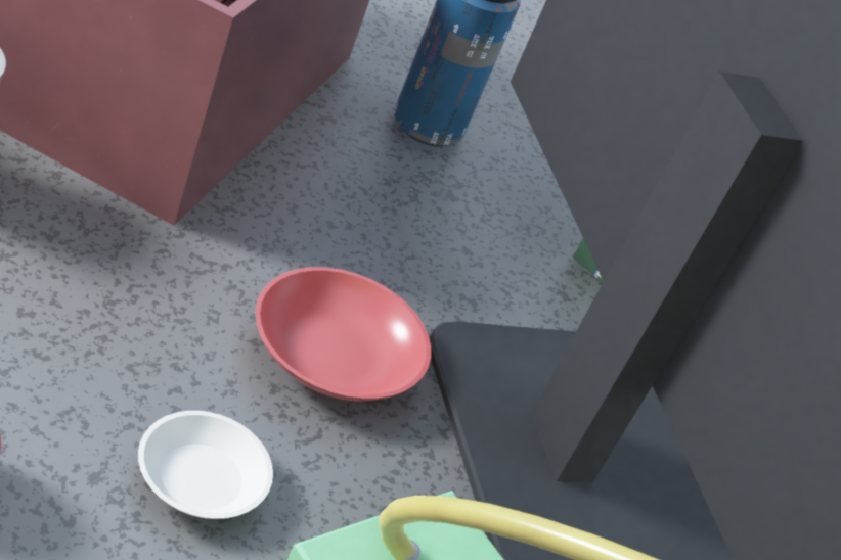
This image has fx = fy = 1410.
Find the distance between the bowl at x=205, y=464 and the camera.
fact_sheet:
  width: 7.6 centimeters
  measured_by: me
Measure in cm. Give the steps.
Physical size: about 7.6 cm (your figure)
Edge pixels: (144, 434), (265, 494)
Size in the image = sqrt((265 - 144)^2 + (494 - 434)^2) = 135 px
Depth = focal length * physical size / size in the image = 1410 * 7.6 / 135 = 79.4 cm
